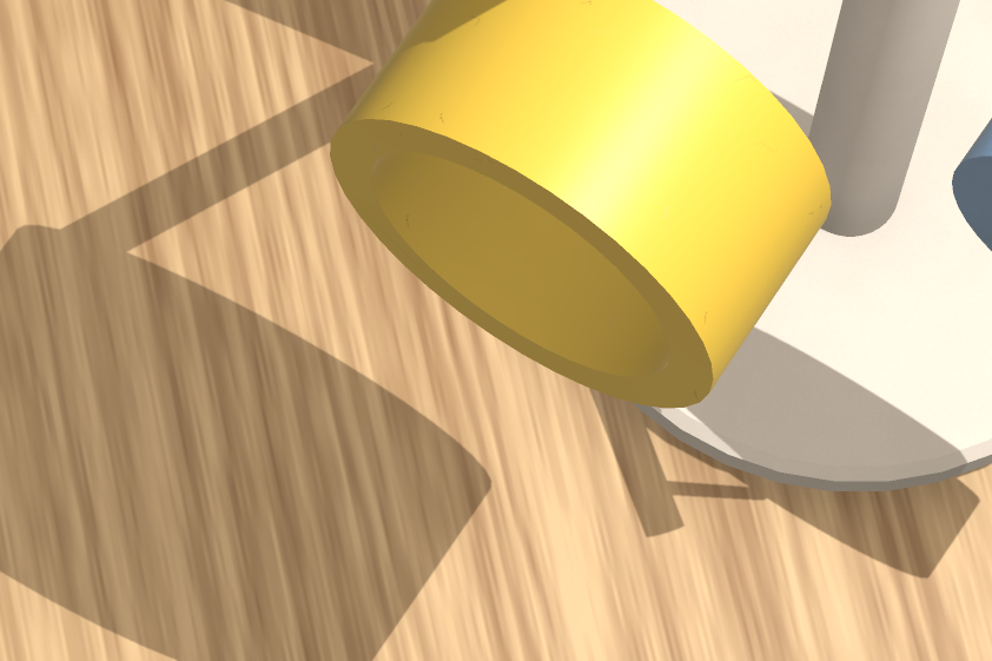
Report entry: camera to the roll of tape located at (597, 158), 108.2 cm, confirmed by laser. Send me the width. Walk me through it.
Depth = 108.2 cm, as given
Edge pixels: (399, 44), (768, 305)
Span in the image = √((768 − 399)² + (305 − 44)²) = 452 px
Focal length ≈ 4390 px
Real span = depth × span in the image ÷ focal length = 108.2 × 452 ÷ 4390 = 11.1 cm
